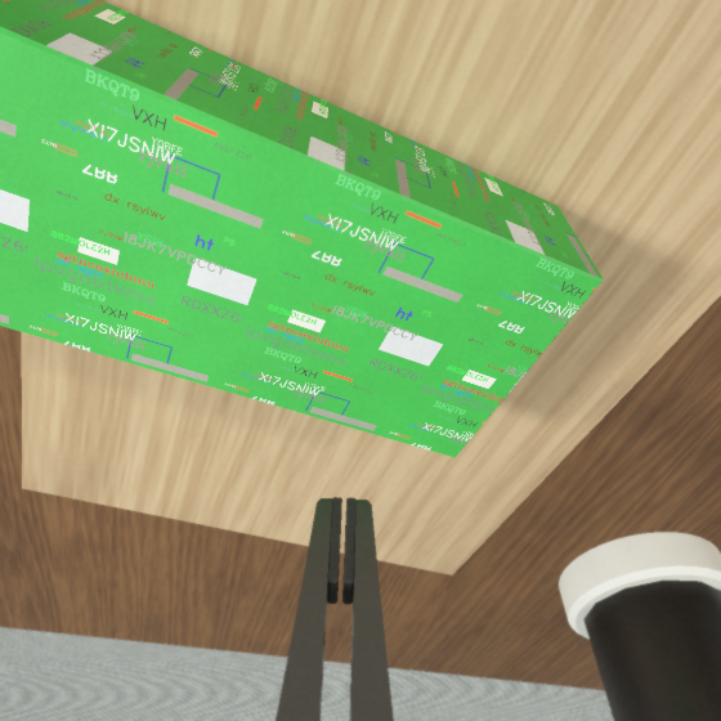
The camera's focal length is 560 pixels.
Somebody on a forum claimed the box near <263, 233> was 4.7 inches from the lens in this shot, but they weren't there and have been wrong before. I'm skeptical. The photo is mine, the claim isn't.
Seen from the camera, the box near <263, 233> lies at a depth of 5.2 inches.
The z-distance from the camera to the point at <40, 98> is 4.4 inches.
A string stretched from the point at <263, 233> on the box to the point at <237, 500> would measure 6.9 inches.
